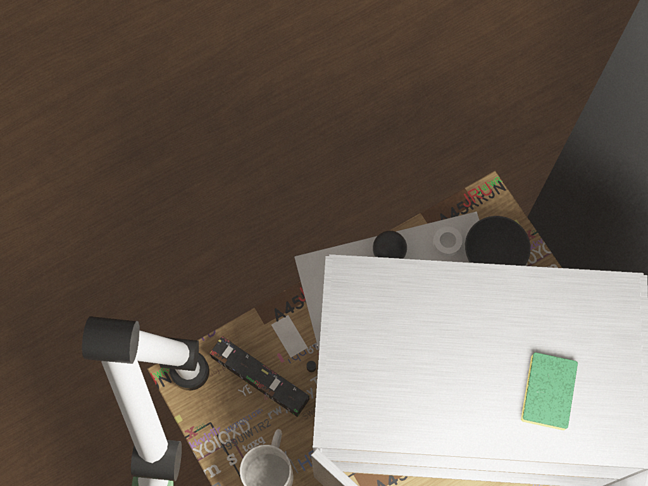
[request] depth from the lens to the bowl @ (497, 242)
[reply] Approx. 2.16 m.
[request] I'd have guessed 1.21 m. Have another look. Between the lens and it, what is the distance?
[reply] Approx. 2.16 m.
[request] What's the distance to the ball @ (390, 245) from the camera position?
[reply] Approx. 2.1 m.
